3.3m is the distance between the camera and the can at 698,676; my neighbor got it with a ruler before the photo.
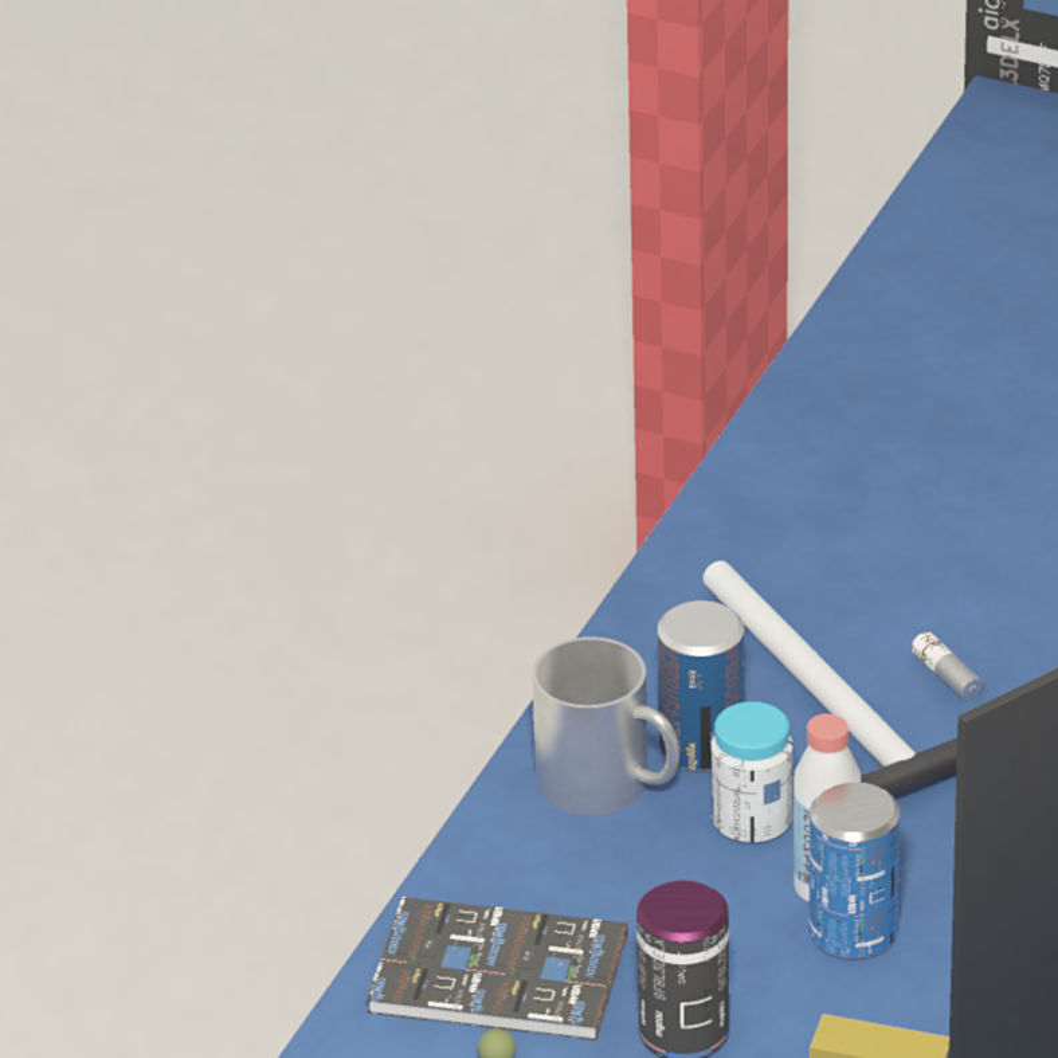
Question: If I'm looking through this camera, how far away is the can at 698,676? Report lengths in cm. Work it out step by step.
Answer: Depth = 330.0 cm (given)
No estimate is needed, so the answer is 330.0 cm.
